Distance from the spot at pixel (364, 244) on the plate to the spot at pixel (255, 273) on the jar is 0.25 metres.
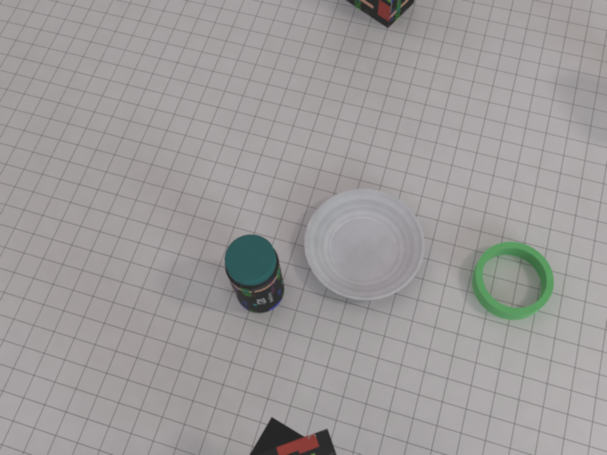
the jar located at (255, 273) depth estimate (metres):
0.95
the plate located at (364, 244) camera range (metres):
1.13
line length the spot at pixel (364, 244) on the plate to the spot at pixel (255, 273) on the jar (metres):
0.25
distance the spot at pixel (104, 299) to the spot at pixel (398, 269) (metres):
0.49
